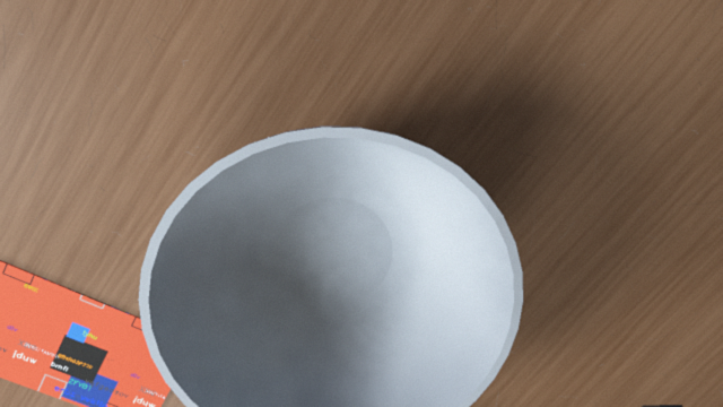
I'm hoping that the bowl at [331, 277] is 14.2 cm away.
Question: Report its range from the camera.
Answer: Somewhere near 22.1 cm.

